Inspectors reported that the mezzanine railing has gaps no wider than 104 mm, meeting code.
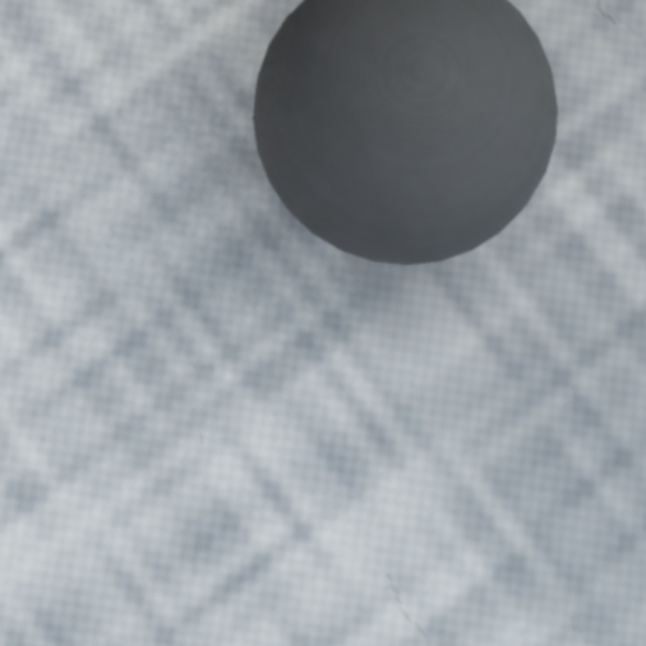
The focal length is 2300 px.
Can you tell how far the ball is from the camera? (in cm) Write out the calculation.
True size: about 4.2 cm
Edges: (298, 220), (513, 5)
Size in pixels = sqrt((513 - 298)^2 + (220 - 5)^2) = 304 px
Distance from the camera = focal length * true size / size in pixels = 2300 * 4.2 / 304 = 31.8 cm
